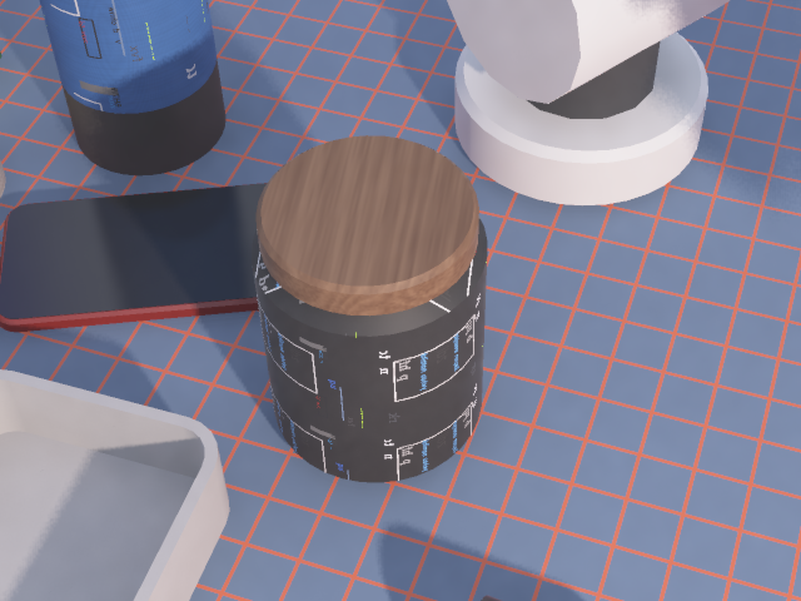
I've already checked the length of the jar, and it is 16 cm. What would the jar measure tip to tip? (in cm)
Based on your figure, 16 cm.
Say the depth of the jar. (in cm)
The depth is 56 cm.
